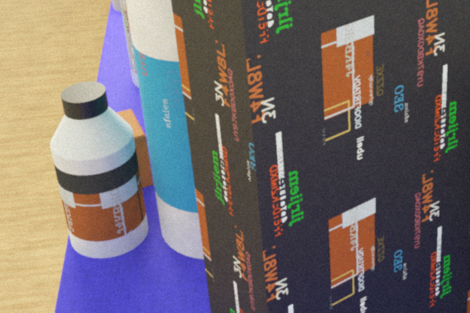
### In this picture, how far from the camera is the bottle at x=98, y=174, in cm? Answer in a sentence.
The camera sees the bottle at x=98, y=174 at a depth of 56.9 cm.

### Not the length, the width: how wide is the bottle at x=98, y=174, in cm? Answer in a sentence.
In reality, the bottle at x=98, y=174 is 5.5 cm wide.

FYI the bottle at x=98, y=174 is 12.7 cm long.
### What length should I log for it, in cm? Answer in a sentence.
The longest visible dimension of the bottle at x=98, y=174 is 12.7 cm.

